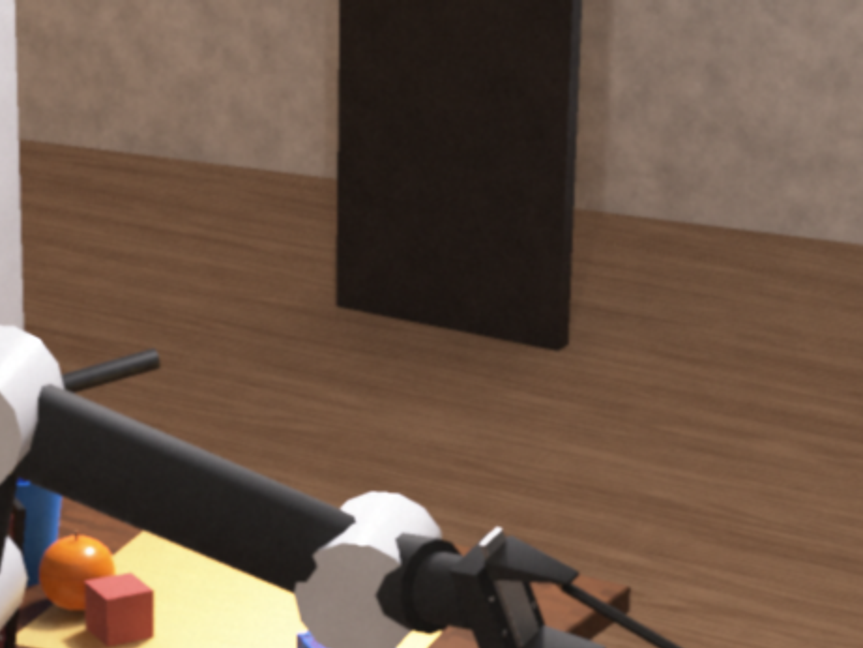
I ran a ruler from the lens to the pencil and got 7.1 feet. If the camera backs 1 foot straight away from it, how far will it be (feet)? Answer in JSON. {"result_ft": 8.1}
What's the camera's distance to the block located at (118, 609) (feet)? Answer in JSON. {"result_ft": 8.6}
